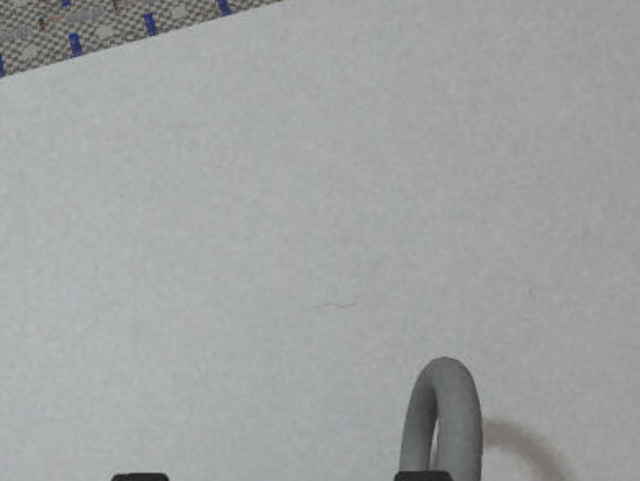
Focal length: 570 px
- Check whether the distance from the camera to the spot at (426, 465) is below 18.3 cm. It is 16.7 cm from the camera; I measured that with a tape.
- yes
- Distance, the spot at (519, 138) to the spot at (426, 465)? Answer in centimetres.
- about 14.4 cm
